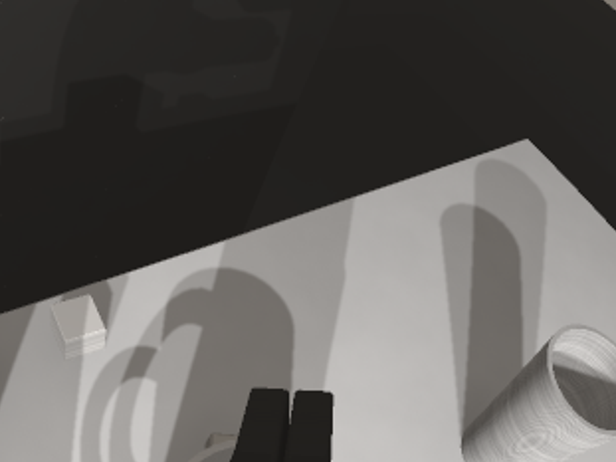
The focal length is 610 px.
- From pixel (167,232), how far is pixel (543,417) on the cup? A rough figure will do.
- 0.83m
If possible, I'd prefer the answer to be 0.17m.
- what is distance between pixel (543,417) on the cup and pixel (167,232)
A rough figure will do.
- 0.83m
